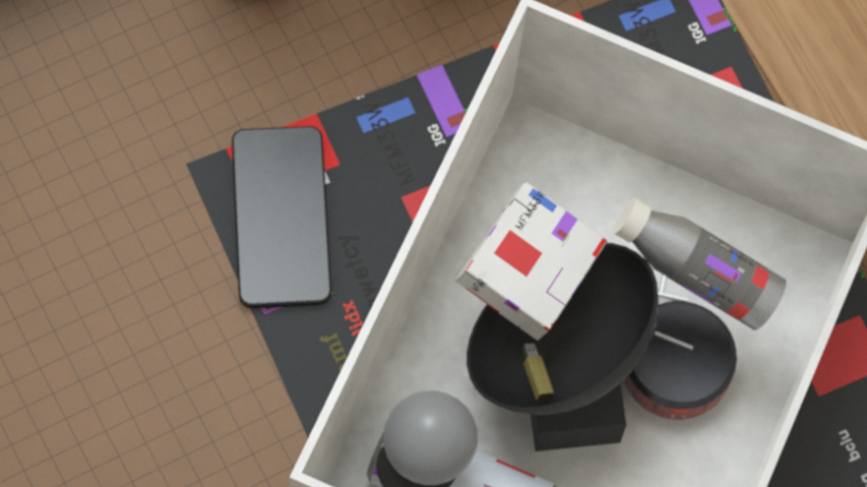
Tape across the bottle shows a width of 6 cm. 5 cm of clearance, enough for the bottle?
No.
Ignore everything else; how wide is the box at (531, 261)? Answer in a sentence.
For the box at (531, 261), the width is 10 cm.
